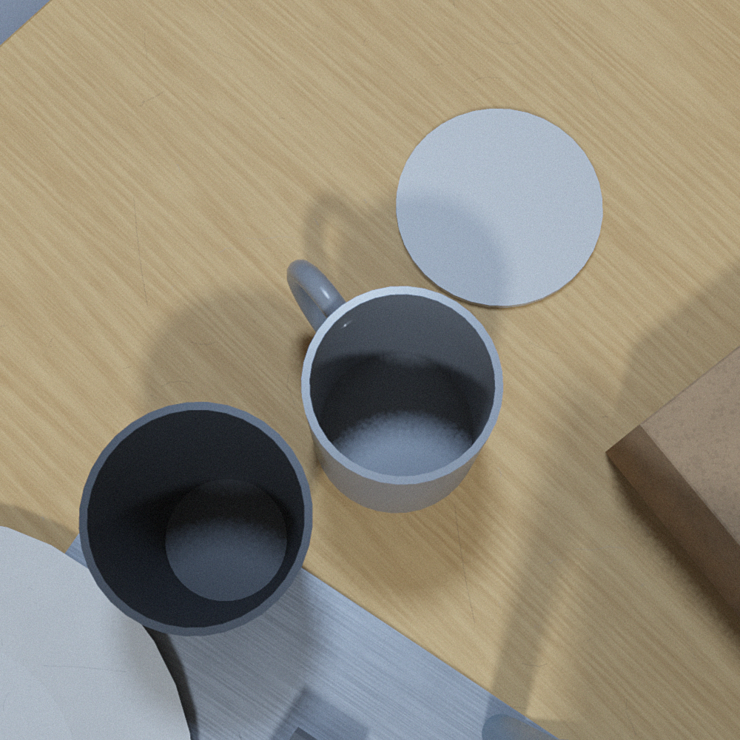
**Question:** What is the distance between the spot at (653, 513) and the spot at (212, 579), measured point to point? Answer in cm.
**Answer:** 19.8

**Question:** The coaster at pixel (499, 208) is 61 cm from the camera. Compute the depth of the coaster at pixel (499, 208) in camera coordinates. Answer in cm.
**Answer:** 61

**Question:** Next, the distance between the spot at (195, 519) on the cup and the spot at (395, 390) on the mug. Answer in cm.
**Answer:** 10.6

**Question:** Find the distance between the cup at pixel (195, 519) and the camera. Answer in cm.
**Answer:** 57.8

